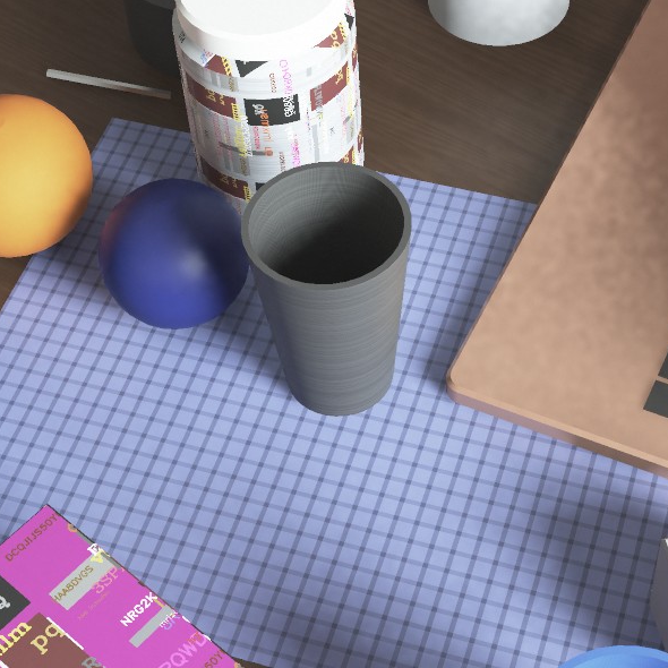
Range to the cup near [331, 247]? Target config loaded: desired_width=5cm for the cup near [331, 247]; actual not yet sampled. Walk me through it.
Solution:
Real span: about 6.1 cm
Opposite edges: (264, 310), (406, 264)
Span in pixels = sqrt((406 - 264)^2 + (310 - 264)^2) = 149 px
Focal length: about 1650 px
Depth = focal length * real span / span in pixels = 1650 * 6.1 / 149 = 67.6 cm
